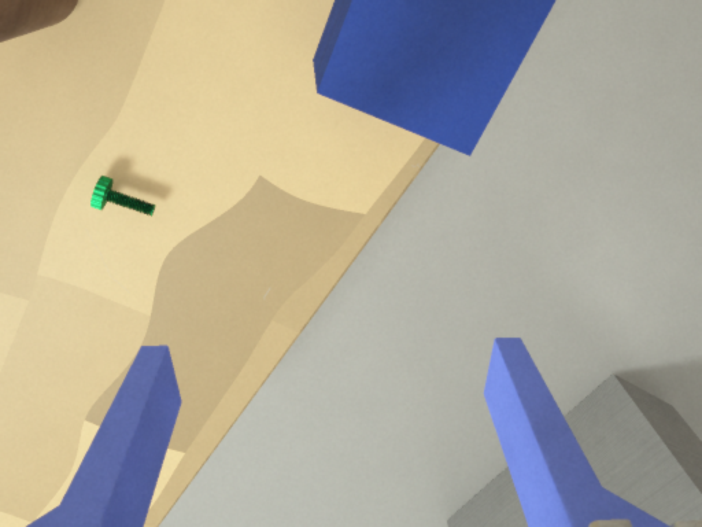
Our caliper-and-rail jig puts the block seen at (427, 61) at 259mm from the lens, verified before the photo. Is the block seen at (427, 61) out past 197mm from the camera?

Yes.

